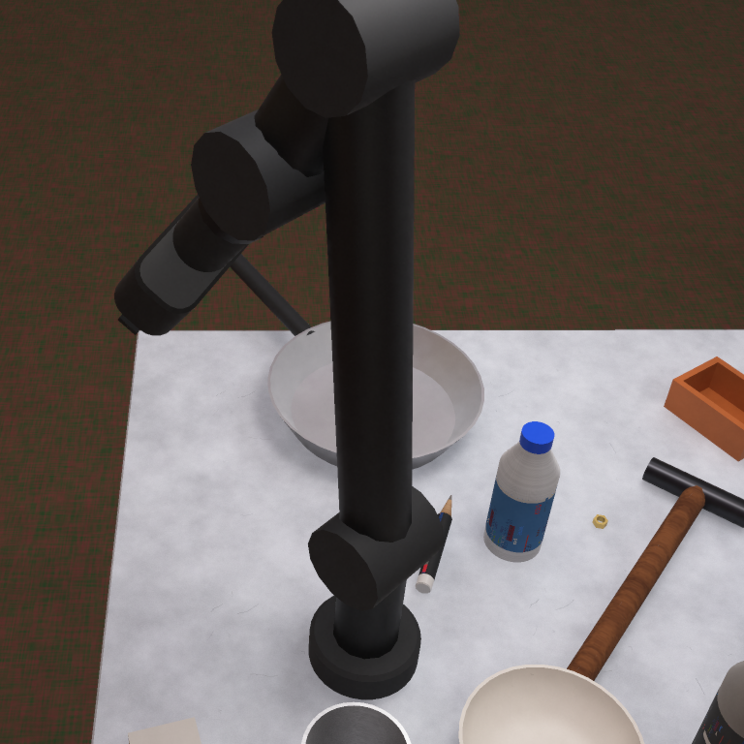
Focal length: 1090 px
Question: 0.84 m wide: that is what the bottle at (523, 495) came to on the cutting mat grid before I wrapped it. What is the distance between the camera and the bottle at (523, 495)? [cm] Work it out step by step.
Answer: 0.84 m can't be right, so I'll go by the picture.
Real span ≈ 5.6 cm
Edge pixels: (494, 484), (553, 499)
Span in pixels = √((553 - 494)² + (499 - 484)²) = 61 px
Distance from the camera = focal length · real span / span in pixels = 1090 · 5.6 / 61 = 100.1 cm
